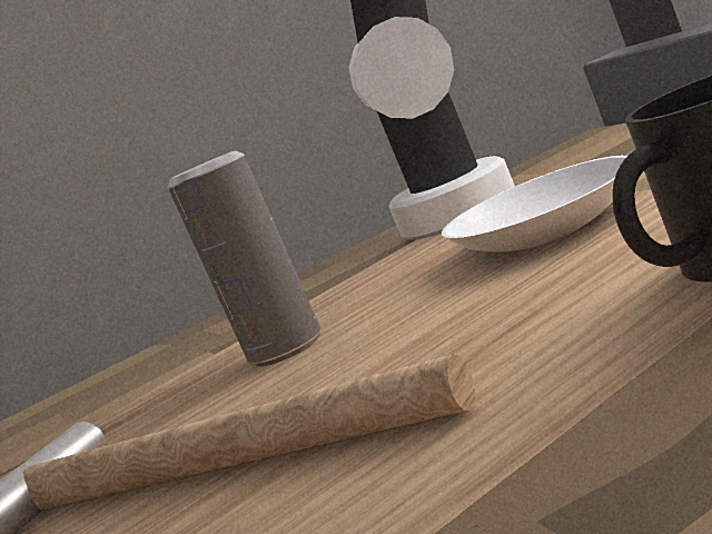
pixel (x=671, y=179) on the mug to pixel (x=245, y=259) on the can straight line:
284 mm.
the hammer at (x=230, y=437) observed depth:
501 mm.
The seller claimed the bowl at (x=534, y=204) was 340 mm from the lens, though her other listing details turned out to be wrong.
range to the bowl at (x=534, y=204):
770 mm.
